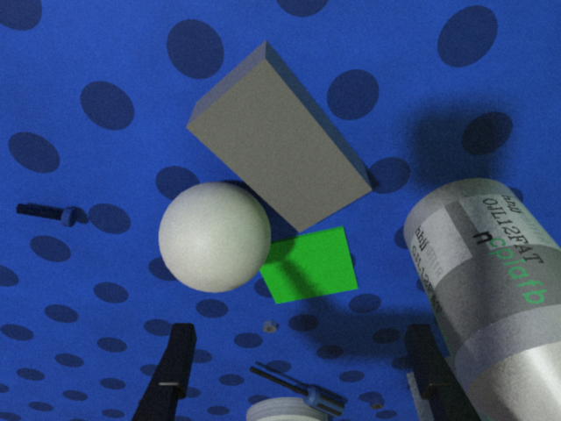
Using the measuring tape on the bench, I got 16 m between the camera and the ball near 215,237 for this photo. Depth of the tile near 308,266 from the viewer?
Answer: 24.1 cm.
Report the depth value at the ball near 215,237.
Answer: 16 m can't be right. It looks like about 15.8 cm.
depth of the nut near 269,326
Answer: 28.1 cm.
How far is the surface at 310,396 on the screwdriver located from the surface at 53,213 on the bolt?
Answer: 27.5 cm.
